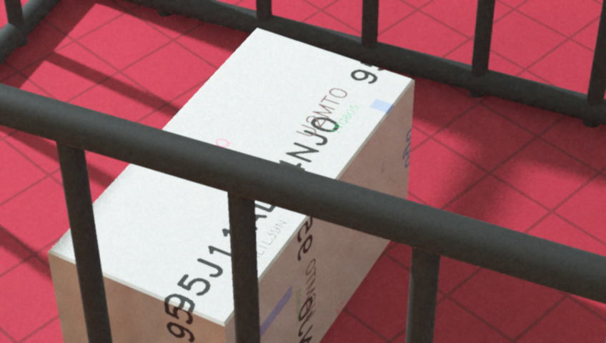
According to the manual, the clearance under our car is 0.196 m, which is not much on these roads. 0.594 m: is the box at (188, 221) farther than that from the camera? No
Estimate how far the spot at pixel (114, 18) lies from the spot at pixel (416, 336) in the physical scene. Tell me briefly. Looks like 0.326 m.
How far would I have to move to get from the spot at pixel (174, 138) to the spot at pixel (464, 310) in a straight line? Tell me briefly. Straight line: 0.192 m.
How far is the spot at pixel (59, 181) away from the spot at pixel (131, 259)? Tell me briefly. Around 0.137 m.
